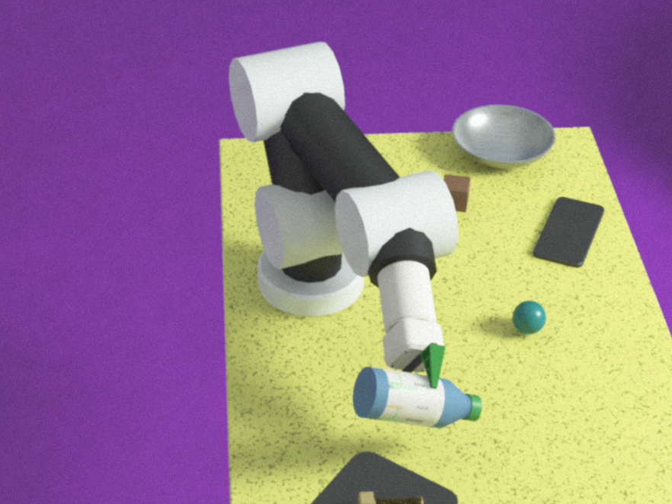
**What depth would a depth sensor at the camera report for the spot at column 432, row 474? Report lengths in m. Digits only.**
1.6

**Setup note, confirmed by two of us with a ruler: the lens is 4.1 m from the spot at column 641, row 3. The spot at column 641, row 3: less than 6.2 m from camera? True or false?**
true

